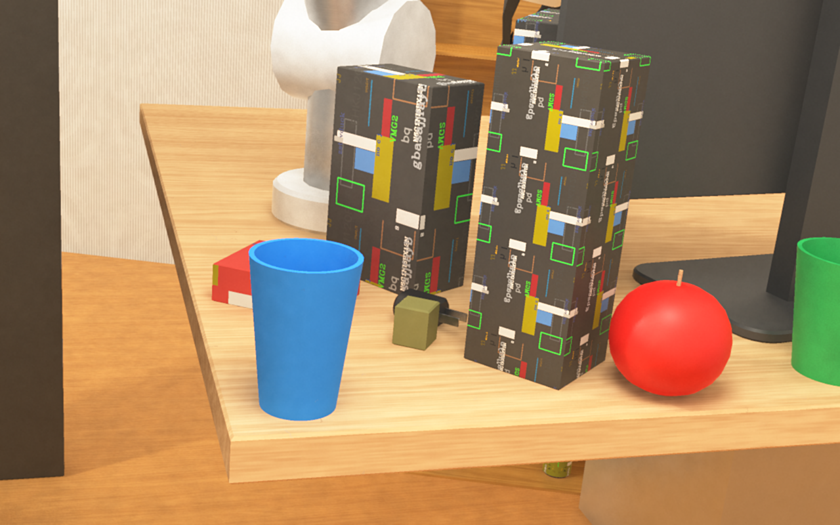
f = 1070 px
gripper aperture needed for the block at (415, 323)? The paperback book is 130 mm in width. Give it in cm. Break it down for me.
Distance ≈ 73.9 cm
Edges: (393, 321), (437, 325)
Span in pixels = sqrt((437 - 393)^2 + (325 - 321)^2) = 44 px
Real span = distance * span in pixels / focal length = 73.9 * 44 / 1070 = 3.0 cm
